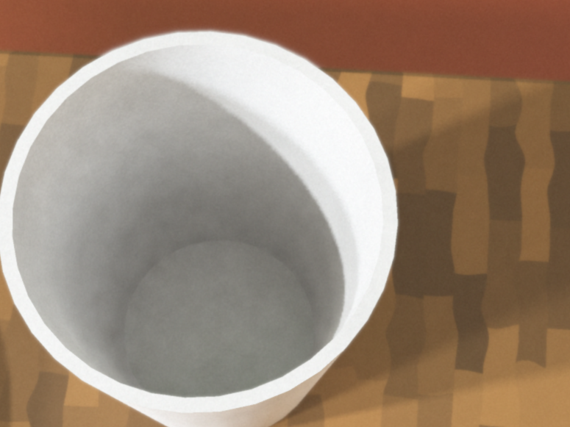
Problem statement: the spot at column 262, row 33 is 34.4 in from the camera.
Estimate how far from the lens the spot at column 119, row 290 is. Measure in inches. 12 in.
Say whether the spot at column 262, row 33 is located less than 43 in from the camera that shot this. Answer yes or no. Yes.
